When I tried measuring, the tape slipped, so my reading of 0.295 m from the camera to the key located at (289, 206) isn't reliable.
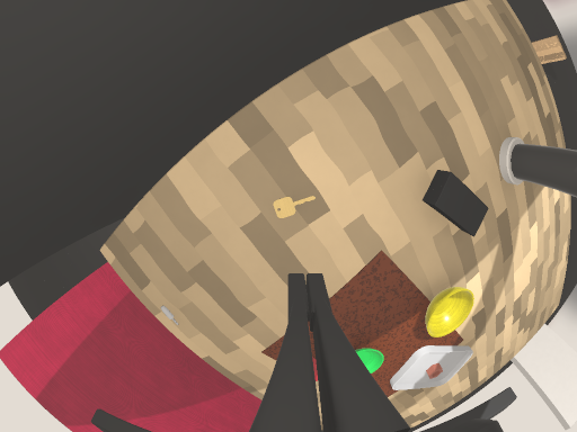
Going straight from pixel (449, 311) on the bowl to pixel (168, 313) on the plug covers 0.532 m.
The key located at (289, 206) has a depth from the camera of 0.298 m.
